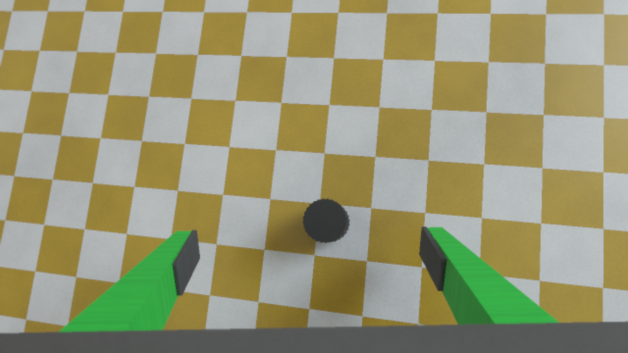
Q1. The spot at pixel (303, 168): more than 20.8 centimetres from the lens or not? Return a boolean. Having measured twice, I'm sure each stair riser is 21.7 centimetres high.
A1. False.

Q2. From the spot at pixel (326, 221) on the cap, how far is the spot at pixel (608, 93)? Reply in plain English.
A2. 12.4 centimetres

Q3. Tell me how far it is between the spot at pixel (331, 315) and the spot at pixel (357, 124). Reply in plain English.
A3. About 8.2 centimetres apart.

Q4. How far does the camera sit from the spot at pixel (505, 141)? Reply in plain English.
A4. Around 16.1 centimetres.

